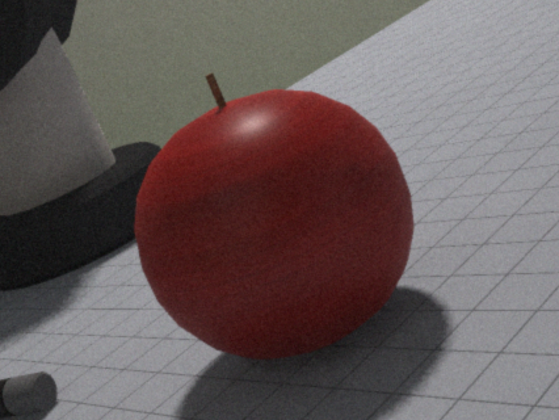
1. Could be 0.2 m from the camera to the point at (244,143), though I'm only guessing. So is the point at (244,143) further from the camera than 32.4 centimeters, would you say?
Nope.
